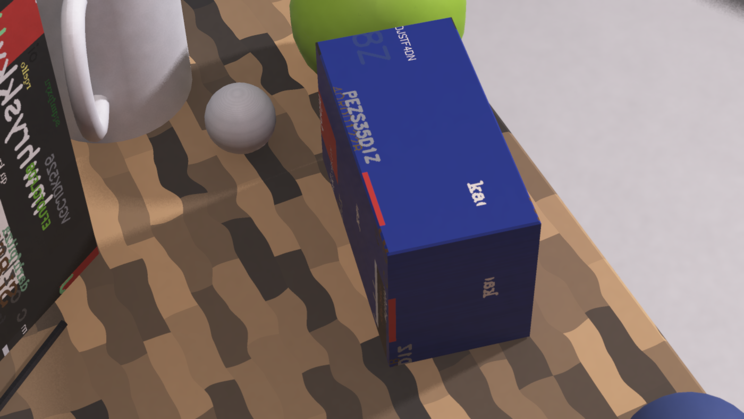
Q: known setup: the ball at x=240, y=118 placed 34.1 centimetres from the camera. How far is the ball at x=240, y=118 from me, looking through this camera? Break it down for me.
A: Depth: about 34.1 cm (your figure)
So the depth is 34.1 cm.
